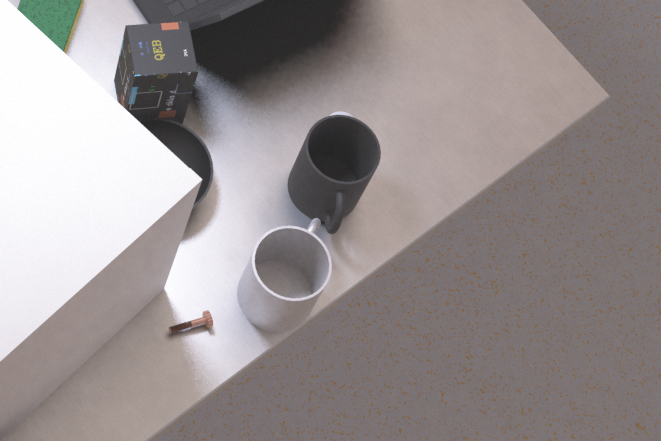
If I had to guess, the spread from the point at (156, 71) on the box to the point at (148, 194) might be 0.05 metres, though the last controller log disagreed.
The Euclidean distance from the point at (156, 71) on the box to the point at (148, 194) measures 0.28 metres.
